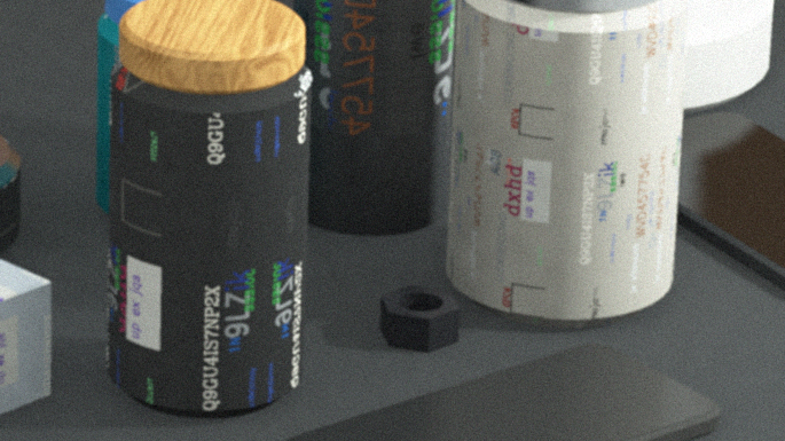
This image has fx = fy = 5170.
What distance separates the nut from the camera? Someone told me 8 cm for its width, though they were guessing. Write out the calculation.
True span ≈ 2.8 cm
Endpoints: (381, 317), (459, 320)
Apparent span = √((459 − 381)² + (320 − 317)²) = 78 px
Depth = focal length × true span ÷ apparent span = 5170 × 2.8 ÷ 78 = 185.6 cm
